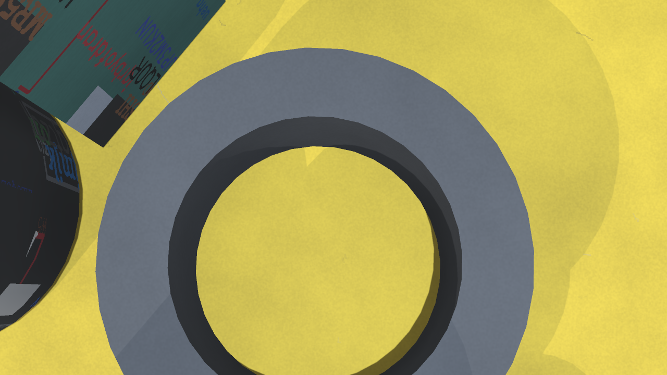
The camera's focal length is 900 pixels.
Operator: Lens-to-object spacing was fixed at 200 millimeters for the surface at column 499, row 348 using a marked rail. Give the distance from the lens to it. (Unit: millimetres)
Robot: 200
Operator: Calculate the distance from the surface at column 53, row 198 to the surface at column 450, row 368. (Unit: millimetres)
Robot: 103
